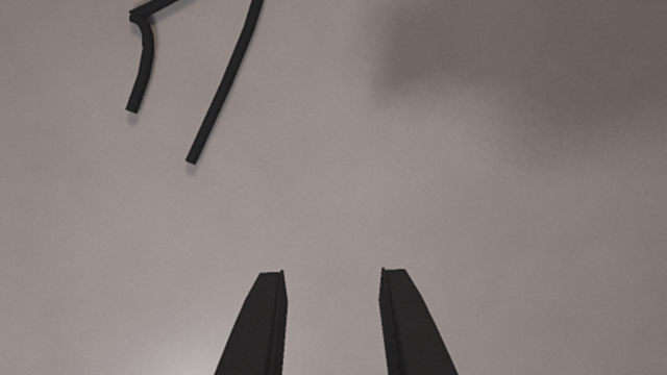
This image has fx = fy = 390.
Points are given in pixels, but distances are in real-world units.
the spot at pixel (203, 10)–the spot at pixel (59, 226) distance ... 4.8 inches
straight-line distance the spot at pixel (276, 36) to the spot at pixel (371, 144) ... 2.7 inches
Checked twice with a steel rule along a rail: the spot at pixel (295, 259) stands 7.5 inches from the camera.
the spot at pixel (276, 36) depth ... 7.3 inches
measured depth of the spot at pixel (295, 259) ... 7.5 inches
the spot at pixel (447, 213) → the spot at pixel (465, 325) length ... 2.2 inches
